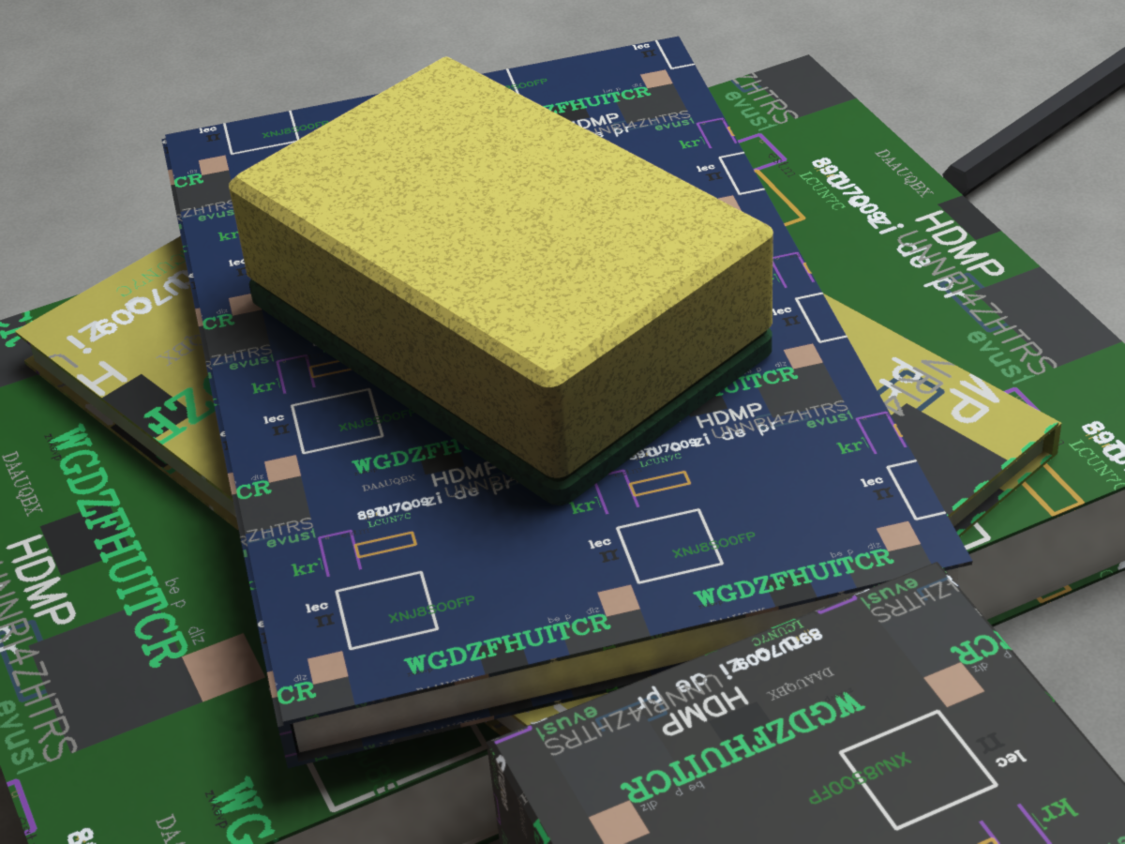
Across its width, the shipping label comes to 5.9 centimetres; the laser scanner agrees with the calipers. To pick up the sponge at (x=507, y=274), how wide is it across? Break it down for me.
Depth ≈ 41.2 cm
Opposite edges: (406, 406), (591, 132)
Size in pixels = √((591 − 406)² + (406 − 132)²) = 331 px
Focal length ≈ 2120 px
Real size = depth × size in pixels ÷ focal length = 41.2 × 331 ÷ 2120 = 6.4 cm
